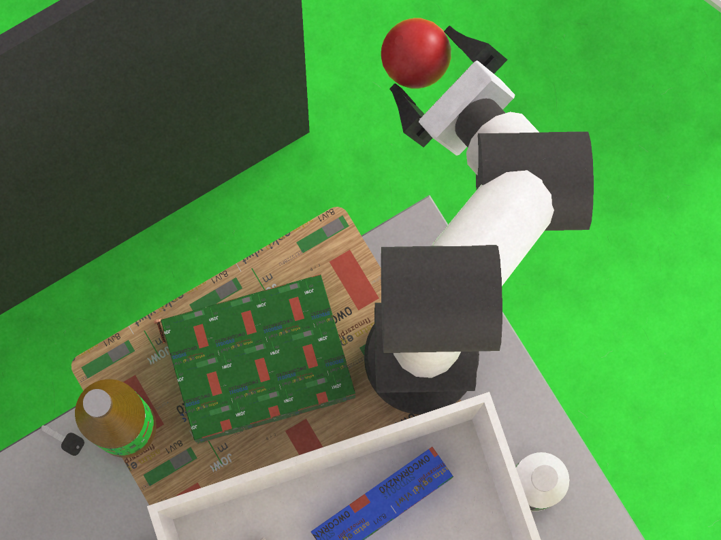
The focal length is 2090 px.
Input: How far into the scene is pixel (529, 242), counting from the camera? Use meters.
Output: 2.13 m.
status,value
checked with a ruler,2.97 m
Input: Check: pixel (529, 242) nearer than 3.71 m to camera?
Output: Yes.
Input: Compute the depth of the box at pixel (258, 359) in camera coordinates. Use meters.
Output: 3.48 m.
